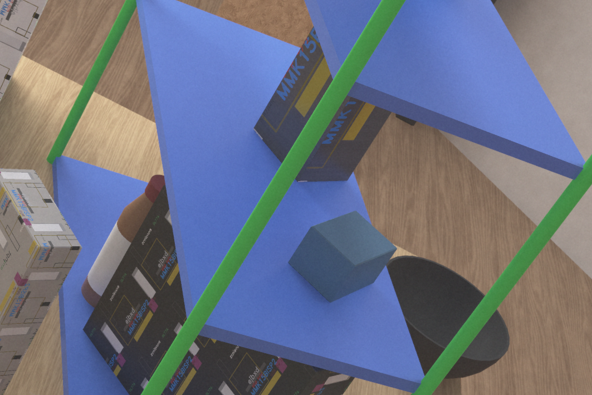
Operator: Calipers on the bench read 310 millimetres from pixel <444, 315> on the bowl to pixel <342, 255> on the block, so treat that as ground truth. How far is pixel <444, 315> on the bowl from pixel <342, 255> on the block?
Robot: 310 millimetres
